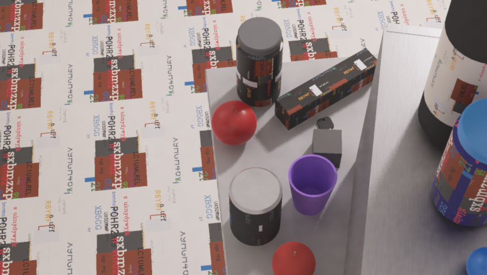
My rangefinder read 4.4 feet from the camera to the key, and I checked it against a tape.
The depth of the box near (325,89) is 4.4 feet.
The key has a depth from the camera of 4.4 feet.
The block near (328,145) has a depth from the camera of 4.2 feet.
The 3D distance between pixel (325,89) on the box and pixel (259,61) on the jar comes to 0.4 feet.
